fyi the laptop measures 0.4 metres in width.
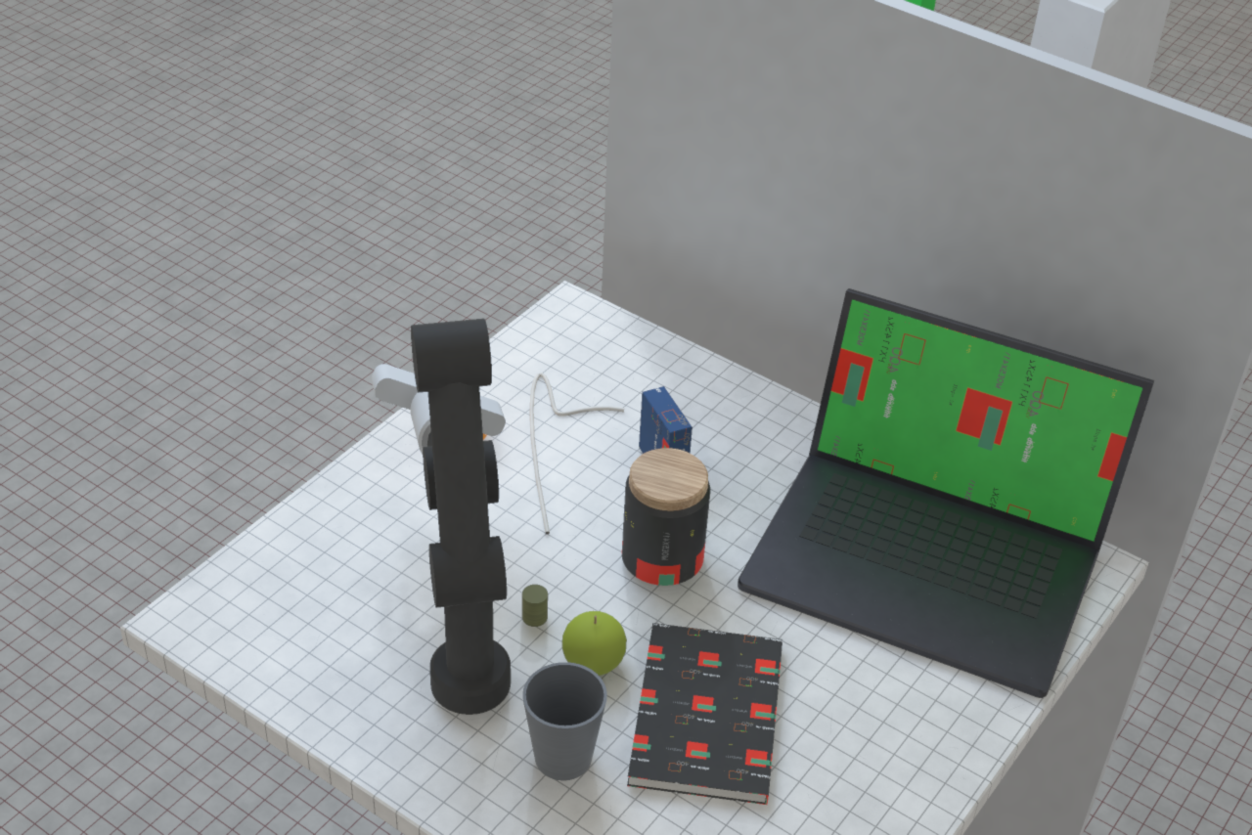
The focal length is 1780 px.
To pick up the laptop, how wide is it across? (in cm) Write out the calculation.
Actual size ≈ 40.0 cm (from the question)
Answer: 40.0 cm
